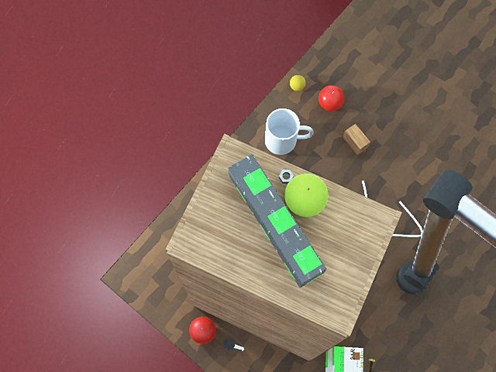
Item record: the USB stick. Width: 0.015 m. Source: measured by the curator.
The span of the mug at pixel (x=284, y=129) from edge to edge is 0.1 m.
